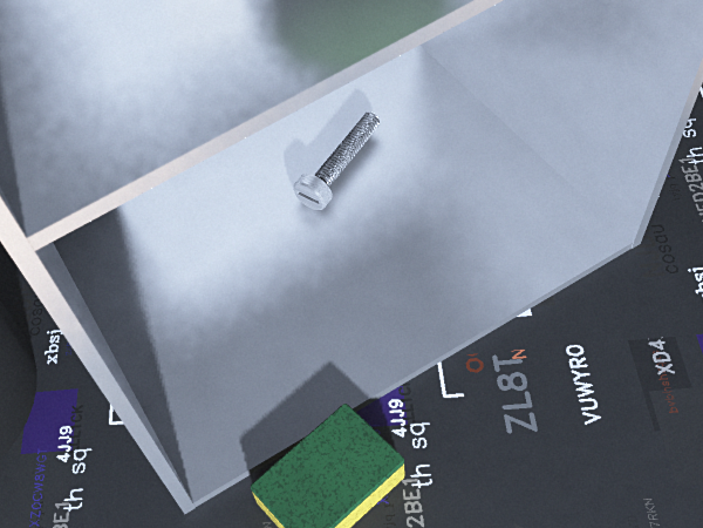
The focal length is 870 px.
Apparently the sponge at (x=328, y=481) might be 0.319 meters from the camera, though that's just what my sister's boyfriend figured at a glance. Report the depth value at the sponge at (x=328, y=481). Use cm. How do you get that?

Actual size ≈ 5.9 cm
Edge pixels: (297, 445), (361, 515)
Size in the image = √((361 − 297)² + (515 − 445)²) = 95 px
Distance = focal length × actual size ÷ size in the image = 870 × 5.9 ÷ 95 = 54.0 cm
